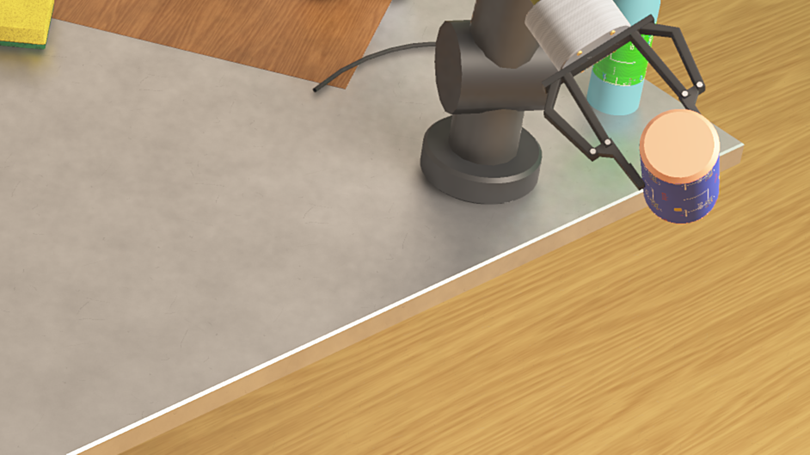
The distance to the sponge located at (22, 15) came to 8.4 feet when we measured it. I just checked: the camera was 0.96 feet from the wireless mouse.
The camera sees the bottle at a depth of 8.1 feet.
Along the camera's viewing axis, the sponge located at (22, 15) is 8.4 feet out.
